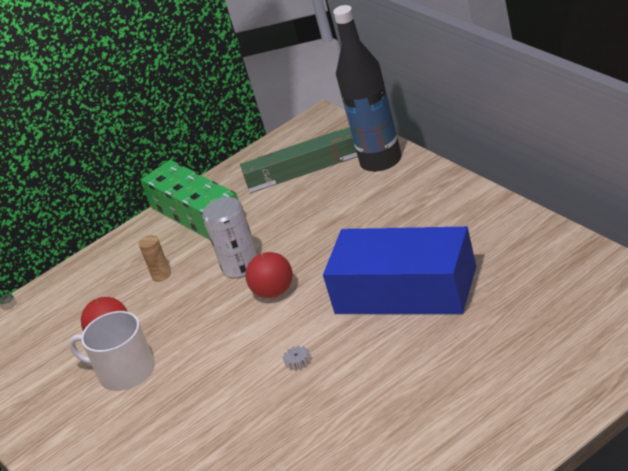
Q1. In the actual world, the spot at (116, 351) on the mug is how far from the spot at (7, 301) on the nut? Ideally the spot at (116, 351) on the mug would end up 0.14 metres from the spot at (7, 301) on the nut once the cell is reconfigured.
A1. roughly 0.36 metres

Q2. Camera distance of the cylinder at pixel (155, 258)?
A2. roughly 2.42 metres

